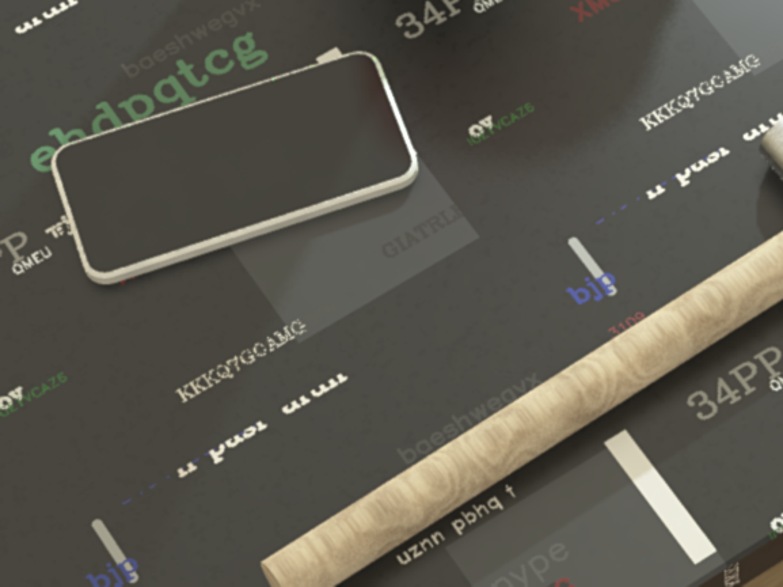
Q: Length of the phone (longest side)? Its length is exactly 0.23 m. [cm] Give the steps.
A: True size ≈ 23.0 cm, as given
Answer: 23.0 cm
